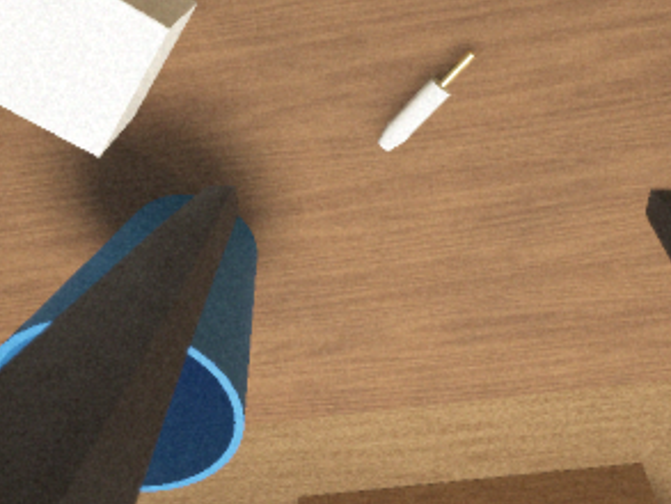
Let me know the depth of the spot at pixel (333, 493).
~60 in.

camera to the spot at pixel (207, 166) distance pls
~10 in.

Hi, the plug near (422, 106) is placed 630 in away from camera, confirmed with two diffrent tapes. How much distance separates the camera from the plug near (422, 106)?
630 in can't be right. It looks like about 9 in.

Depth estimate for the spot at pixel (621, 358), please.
~12 in.

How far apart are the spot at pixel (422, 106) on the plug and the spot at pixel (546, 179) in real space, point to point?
~3 in.

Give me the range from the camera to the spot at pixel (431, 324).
~12 in.

